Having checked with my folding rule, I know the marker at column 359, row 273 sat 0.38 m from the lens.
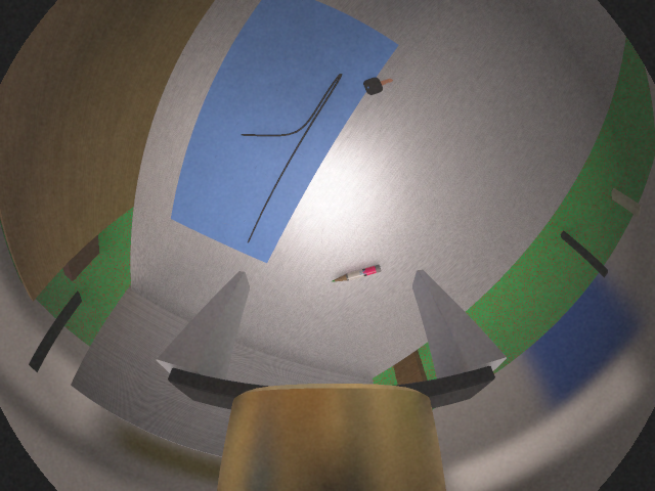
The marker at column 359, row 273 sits 0.38 m from the camera.
